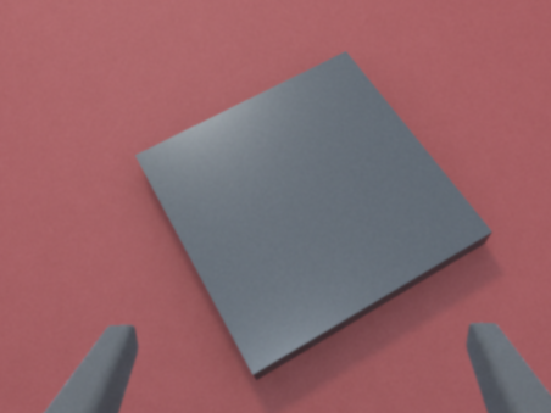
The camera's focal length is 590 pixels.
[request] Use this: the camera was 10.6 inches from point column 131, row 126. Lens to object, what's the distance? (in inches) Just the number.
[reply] 10.6
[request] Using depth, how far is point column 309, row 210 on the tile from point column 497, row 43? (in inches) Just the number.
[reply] 5
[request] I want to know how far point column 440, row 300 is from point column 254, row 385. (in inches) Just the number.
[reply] 3
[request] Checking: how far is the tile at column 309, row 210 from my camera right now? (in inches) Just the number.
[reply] 9.1
